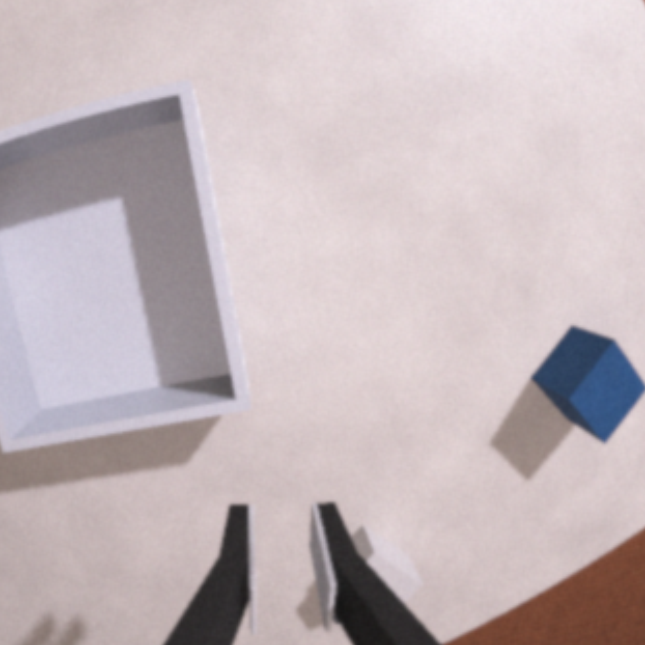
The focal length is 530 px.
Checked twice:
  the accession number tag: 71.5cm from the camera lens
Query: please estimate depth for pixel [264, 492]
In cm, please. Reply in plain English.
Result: Around 37.2cm.
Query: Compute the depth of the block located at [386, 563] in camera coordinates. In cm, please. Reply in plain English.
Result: Roughly 35.3cm from the viewpoint.
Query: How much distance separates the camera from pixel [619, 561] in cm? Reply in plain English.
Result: 154.4cm from the camera.
